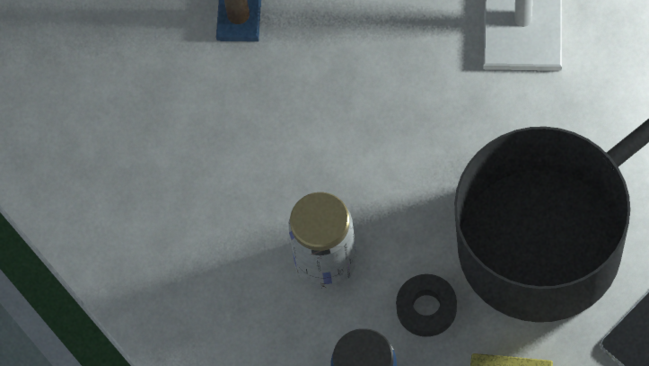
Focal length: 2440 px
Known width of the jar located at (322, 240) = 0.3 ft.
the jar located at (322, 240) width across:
0.3 ft
